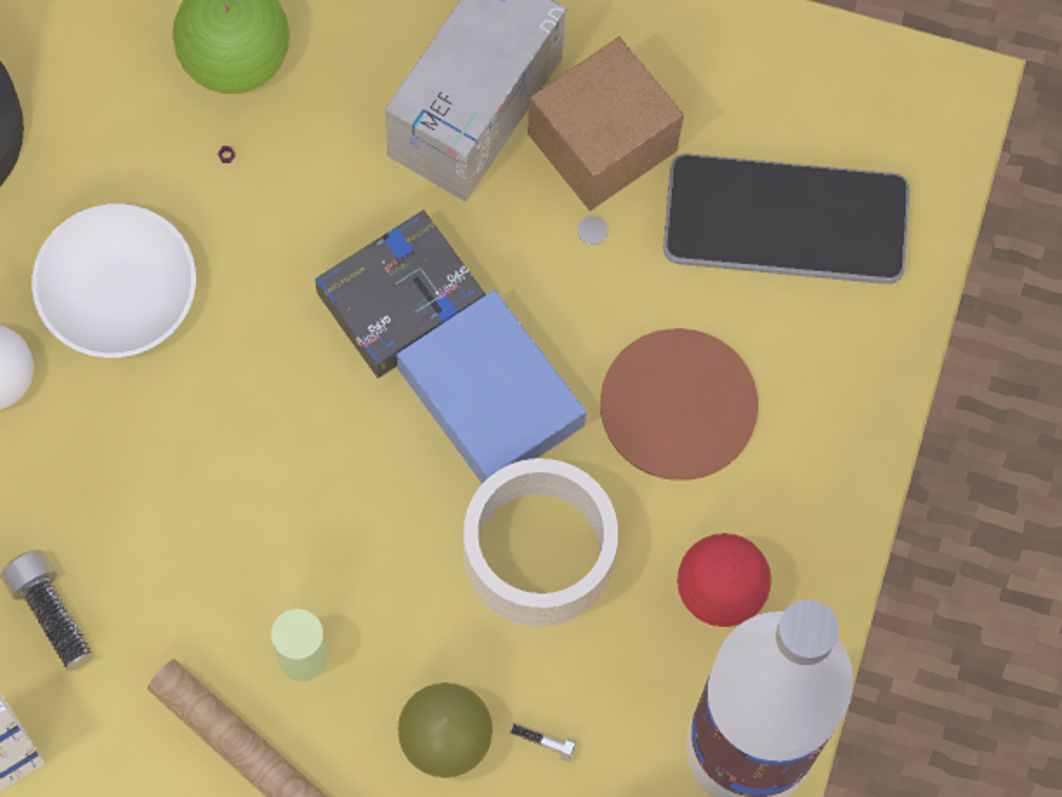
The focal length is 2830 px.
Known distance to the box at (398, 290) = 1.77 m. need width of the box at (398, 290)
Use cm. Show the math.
Depth = 177.0 cm (as stated)
Opposite edges: (343, 331), (453, 252)
Size in the image = sqrt((453 - 343)^2 + (331 - 252)^2) = 135 px
Actual size = depth * size in the image / focal length = 177.0 * 135 / 2830 = 8.4 cm
